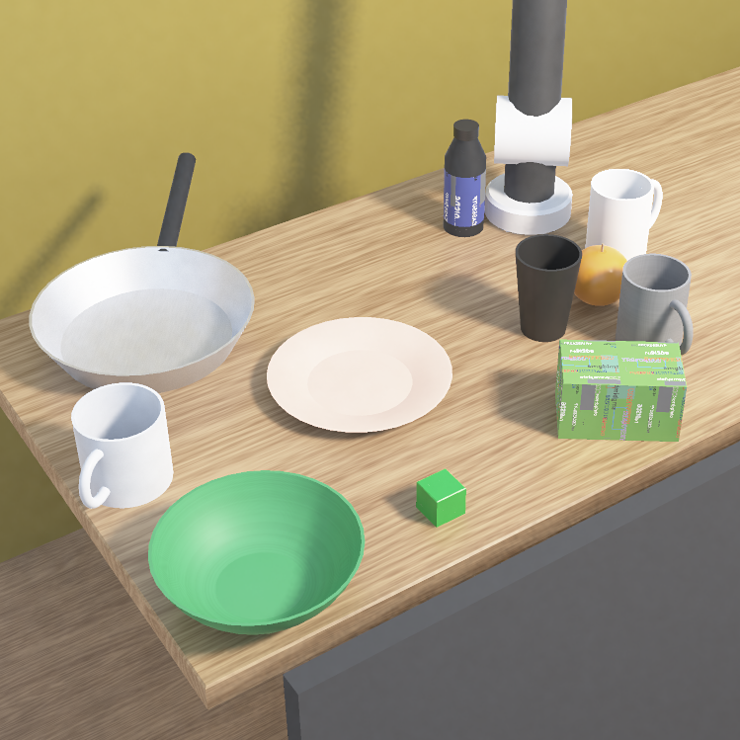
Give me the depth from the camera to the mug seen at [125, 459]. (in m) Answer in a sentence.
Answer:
It's about 1.29 meters away.
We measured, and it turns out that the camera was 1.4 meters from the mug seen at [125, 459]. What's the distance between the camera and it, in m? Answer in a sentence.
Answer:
The camera is 1.4 meters from the mug seen at [125, 459].
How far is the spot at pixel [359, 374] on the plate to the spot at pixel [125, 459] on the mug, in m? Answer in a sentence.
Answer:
I get 0.32 meters.
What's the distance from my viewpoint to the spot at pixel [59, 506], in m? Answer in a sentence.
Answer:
The camera is 2.3 meters from the spot at pixel [59, 506].
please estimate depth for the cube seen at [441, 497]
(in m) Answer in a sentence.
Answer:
The camera is 1.39 meters from the cube seen at [441, 497].
